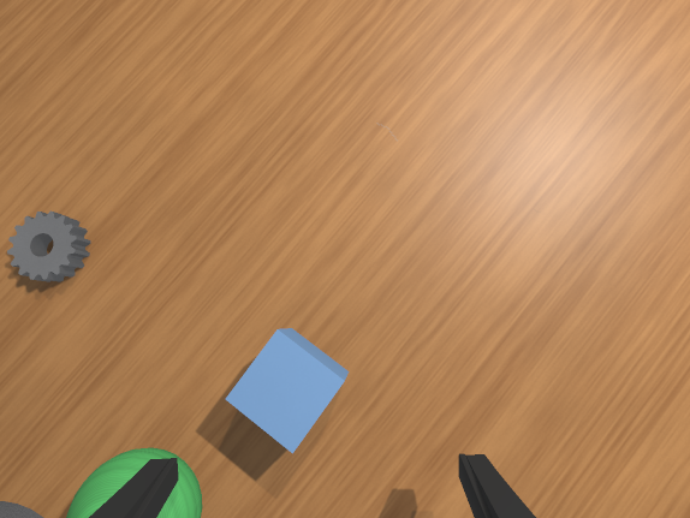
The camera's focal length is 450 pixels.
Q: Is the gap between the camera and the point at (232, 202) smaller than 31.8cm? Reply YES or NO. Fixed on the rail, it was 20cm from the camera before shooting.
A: YES
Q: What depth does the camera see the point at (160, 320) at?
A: 19.4cm
